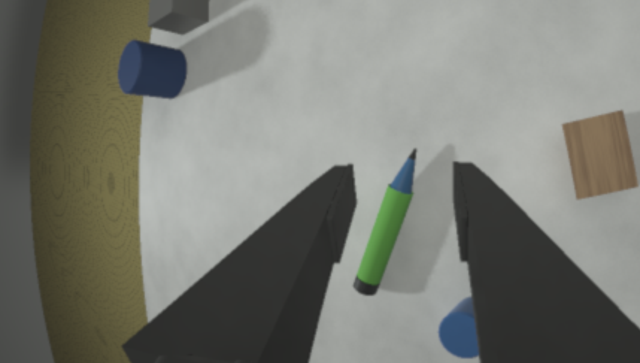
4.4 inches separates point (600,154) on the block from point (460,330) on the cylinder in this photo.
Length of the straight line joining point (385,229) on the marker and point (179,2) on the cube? 9.8 inches
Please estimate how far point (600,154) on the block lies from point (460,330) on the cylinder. 4.4 inches
